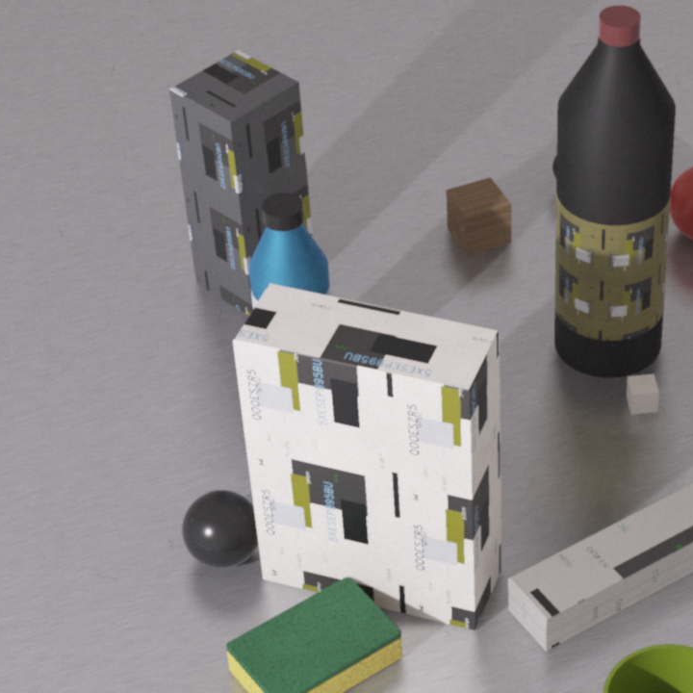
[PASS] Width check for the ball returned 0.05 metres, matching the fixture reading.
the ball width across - 0.05 metres
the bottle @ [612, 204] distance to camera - 1.43 metres
